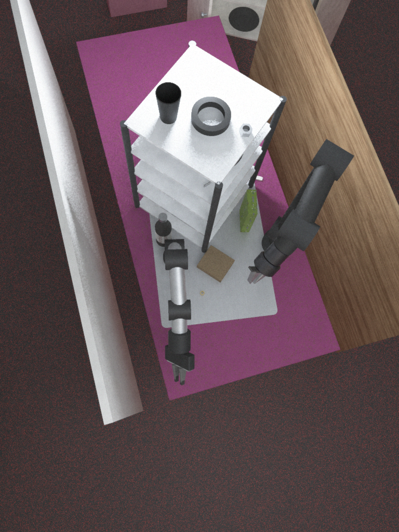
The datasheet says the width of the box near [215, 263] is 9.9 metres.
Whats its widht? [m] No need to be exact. That 9.9 metres doesn't fit this picture. I'd estimate 0.1 metres.
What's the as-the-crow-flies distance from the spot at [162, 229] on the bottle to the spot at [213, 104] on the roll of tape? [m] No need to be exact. 0.5 metres.
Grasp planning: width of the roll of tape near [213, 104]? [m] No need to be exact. 0.1 metres.
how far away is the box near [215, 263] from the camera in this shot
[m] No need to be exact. 1.7 metres.
